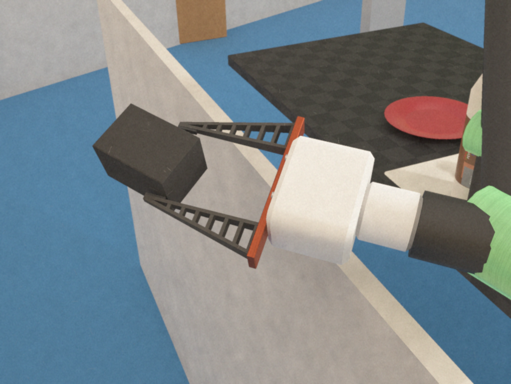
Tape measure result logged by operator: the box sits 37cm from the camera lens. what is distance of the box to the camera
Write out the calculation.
Distance ≈ 37.0 cm (your figure)
There's nothing to calculate: the depth is 37.0 cm.
